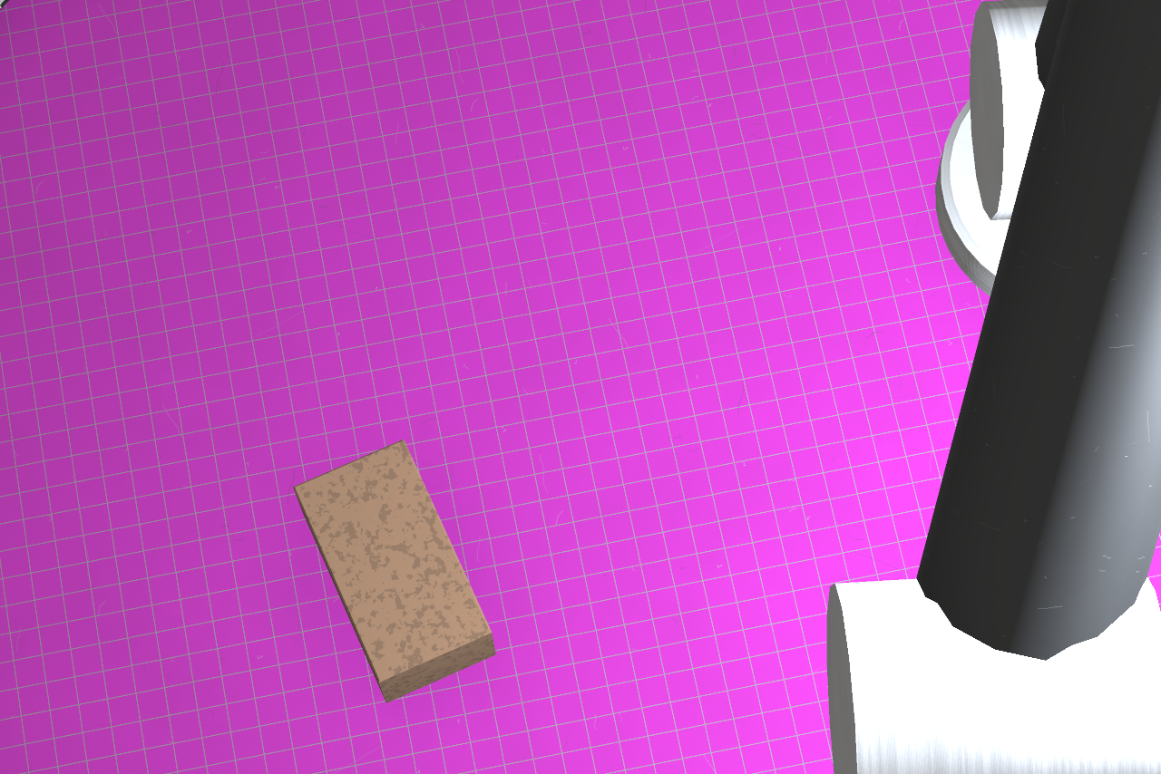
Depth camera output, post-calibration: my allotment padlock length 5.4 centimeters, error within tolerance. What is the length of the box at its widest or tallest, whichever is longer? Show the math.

Depth ≈ 130.2 cm
Edges: (349, 463), (443, 677)
Size in the image = √((443 - 349)² + (677 - 463)²) = 234 px
Focal length ≈ 2780 px
Physical size = depth × size in the image / focal length = 130.2 × 234 / 2780 = 11.0 cm
